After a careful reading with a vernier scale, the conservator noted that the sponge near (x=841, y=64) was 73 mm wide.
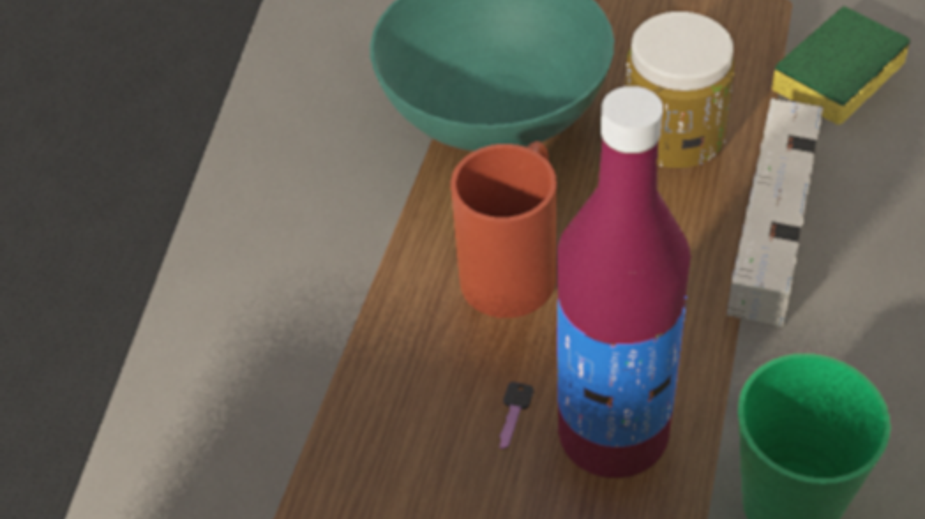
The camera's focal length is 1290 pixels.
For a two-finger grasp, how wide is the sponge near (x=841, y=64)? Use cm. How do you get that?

Actual size = 7.3 cm, as given
There's nothing to calculate: the width is 7.3 cm.
